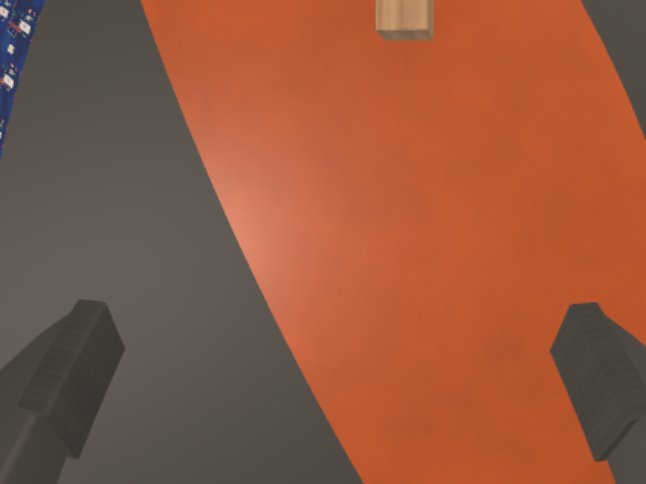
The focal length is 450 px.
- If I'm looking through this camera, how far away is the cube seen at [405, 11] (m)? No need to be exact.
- Around 0.16 metres.
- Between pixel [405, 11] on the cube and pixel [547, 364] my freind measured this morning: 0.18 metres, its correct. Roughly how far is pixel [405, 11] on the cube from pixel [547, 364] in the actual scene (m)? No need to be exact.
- You said it's 0.18 metres.
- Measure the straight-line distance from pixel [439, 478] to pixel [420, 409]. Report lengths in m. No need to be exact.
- Straight line: 0.05 metres.
